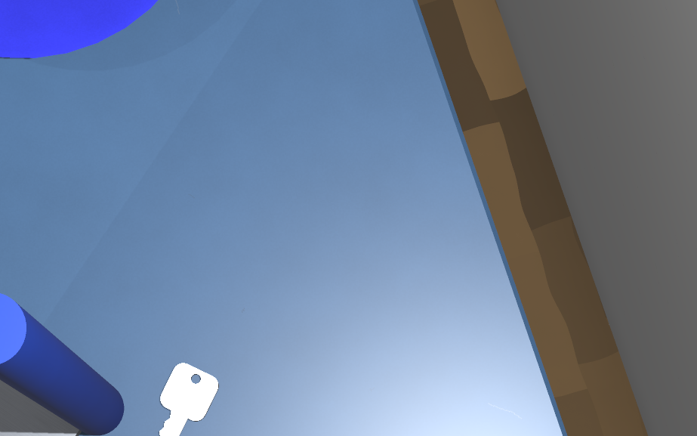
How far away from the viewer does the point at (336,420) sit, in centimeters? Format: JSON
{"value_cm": 102.2}
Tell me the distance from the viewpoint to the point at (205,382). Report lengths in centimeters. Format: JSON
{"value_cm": 102.3}
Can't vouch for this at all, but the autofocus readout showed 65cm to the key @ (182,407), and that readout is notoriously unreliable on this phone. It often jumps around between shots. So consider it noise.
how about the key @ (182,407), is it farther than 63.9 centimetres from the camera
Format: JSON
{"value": true}
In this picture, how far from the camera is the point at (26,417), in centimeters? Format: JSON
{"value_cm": 101.6}
